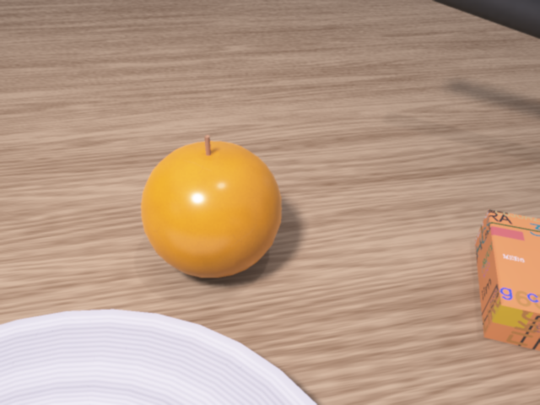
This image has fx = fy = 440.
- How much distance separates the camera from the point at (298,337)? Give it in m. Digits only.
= 0.217
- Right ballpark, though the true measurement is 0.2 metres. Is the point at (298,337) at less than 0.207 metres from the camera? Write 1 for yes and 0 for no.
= 1
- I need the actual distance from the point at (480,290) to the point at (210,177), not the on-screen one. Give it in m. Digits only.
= 0.145
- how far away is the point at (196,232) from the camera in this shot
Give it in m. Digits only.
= 0.188
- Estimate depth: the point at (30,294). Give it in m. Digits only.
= 0.216
